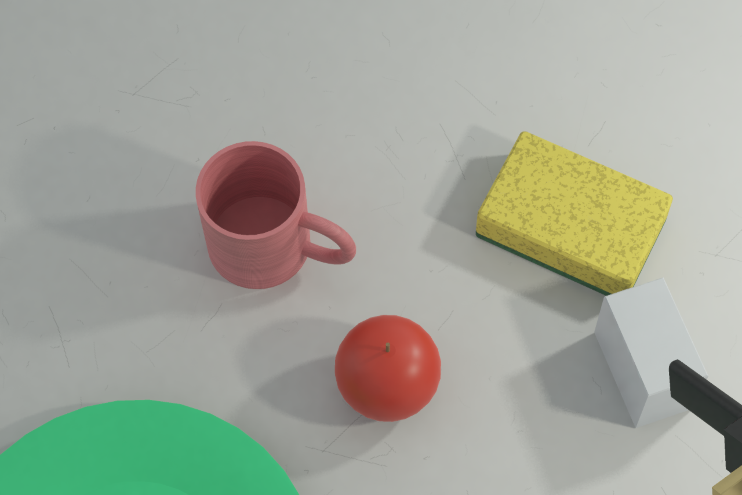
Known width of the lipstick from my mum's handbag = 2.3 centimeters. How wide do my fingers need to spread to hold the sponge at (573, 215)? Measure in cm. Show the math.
Distance from the camera ≈ 116.7 cm
Edge pixels: (547, 269), (596, 162)
Apparent size = √((596 - 547)² + (269 - 162)²) = 118 px
Focal length ≈ 1770 px
Physical size = distance from the camera · apparent size / focal length = 116.7 · 118 / 1770 = 7.8 cm
